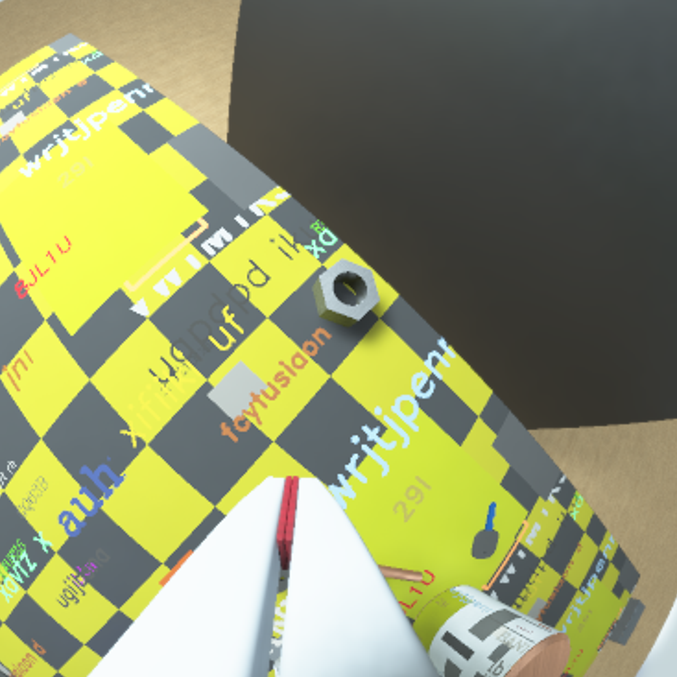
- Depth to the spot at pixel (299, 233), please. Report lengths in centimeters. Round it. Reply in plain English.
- The distance from the camera to the spot at pixel (299, 233) is 24 centimeters.
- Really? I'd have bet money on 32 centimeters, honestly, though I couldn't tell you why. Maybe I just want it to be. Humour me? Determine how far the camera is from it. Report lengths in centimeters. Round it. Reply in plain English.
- Measured from the camera, the spot at pixel (299, 233) is 24 centimeters away.
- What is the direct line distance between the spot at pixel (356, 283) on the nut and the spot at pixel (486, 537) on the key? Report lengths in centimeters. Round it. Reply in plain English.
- The direct distance between the spot at pixel (356, 283) on the nut and the spot at pixel (486, 537) on the key works out to 23 centimeters.
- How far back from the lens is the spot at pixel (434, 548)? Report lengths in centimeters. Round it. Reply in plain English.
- The distance from the camera to the spot at pixel (434, 548) is 22 centimeters.
